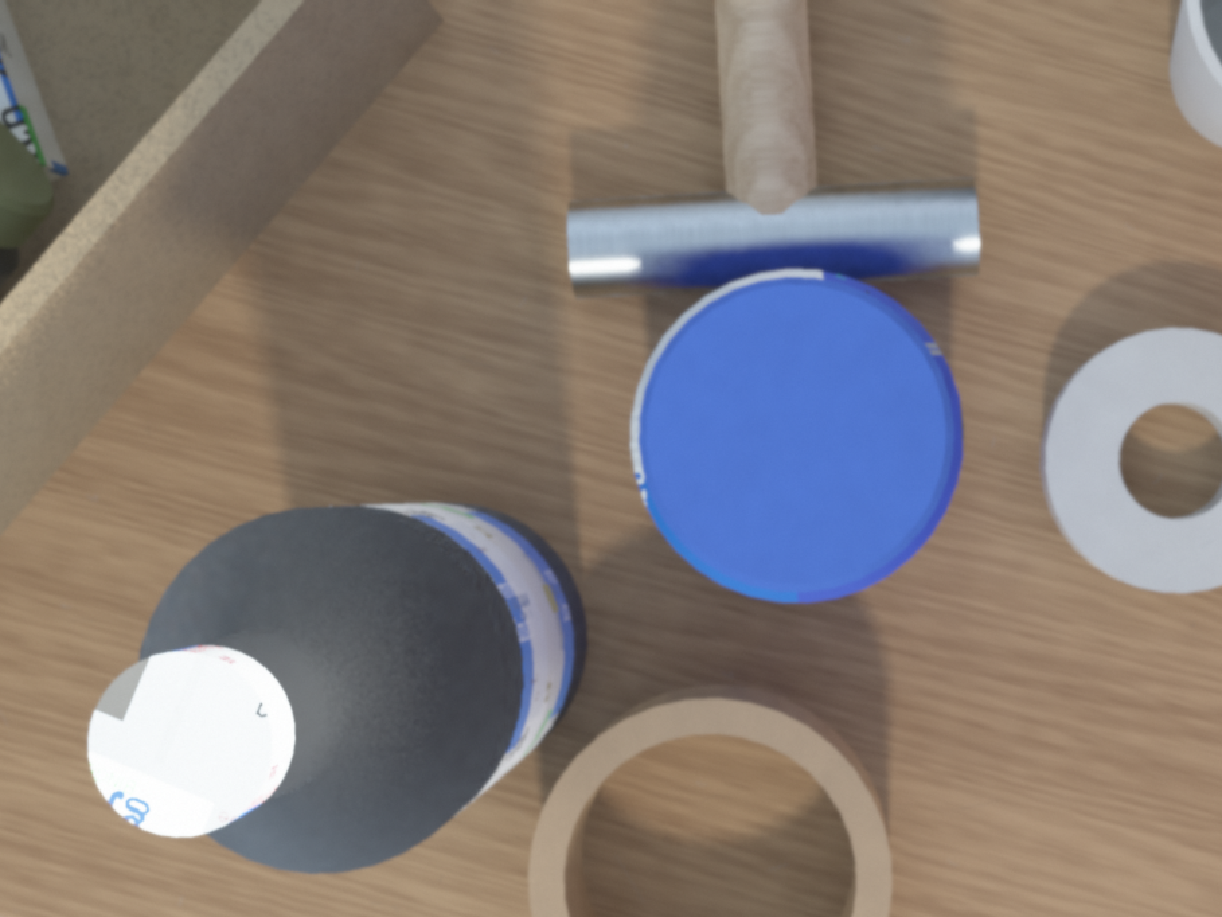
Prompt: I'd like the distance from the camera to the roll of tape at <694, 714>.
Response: Its depth is about 26.8 in.

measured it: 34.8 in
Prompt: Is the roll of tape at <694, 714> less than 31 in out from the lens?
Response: no

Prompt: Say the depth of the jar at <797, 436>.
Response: Depth: 32.2 in.

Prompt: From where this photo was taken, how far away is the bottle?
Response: 25 in from the camera.

